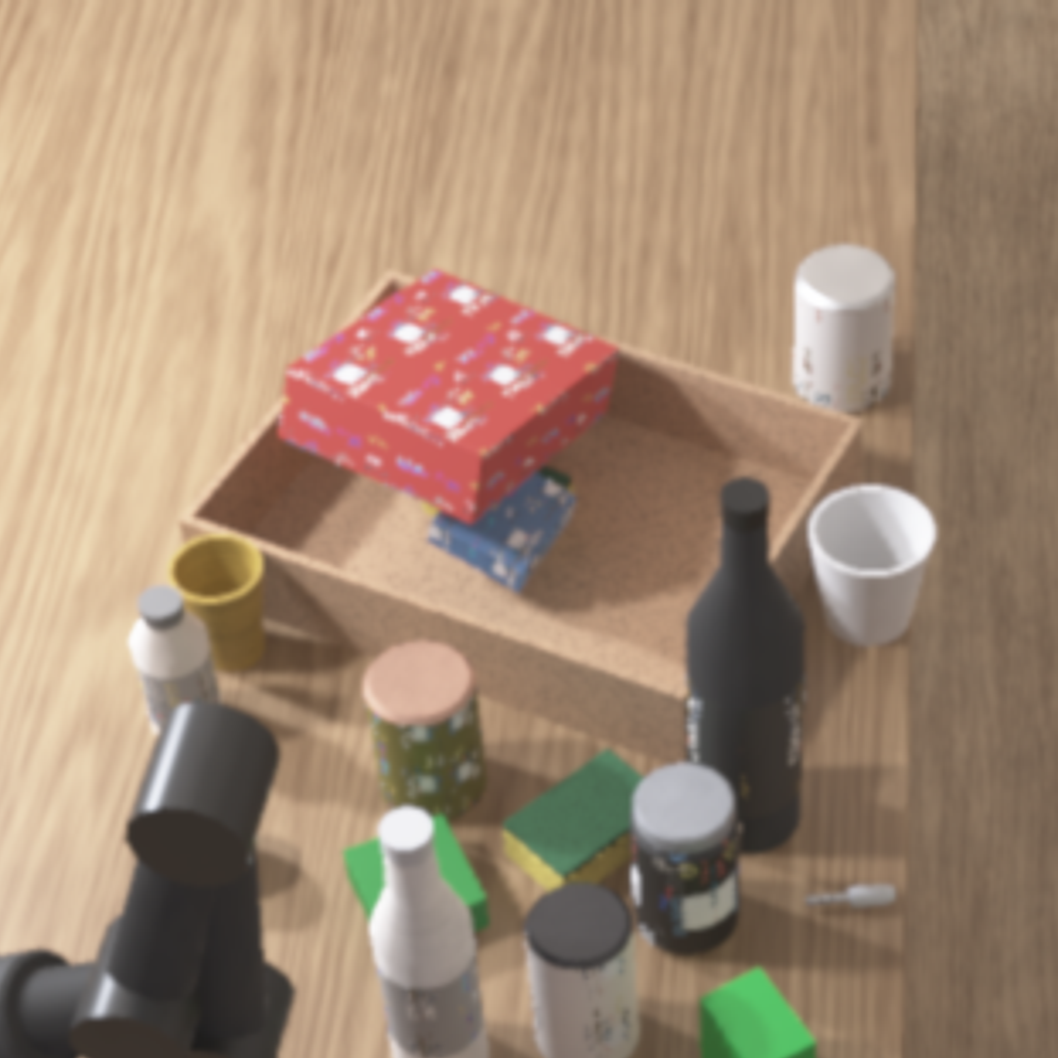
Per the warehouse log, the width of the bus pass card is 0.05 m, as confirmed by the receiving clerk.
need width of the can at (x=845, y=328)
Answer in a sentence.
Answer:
Width-wise, the can at (x=845, y=328) comes in at 0.07 m.
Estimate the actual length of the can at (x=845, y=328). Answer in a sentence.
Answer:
Along its longest axis, the can at (x=845, y=328) measures 0.12 m.
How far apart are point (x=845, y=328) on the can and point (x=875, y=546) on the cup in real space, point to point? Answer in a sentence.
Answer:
The segment joining point (x=845, y=328) on the can and point (x=875, y=546) on the cup has a length of 0.19 m.
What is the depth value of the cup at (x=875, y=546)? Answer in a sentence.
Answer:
Measured from the camera, the cup at (x=875, y=546) is 1.96 m away.
